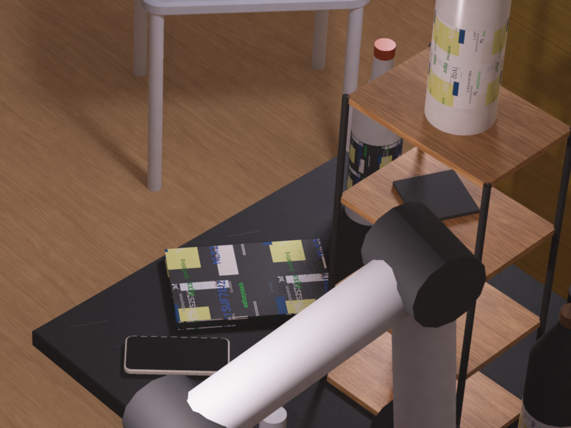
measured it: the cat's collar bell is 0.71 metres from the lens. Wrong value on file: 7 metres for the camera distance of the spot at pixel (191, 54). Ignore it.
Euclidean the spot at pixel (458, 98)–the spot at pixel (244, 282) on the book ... 0.6 metres
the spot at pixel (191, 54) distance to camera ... 5.1 metres
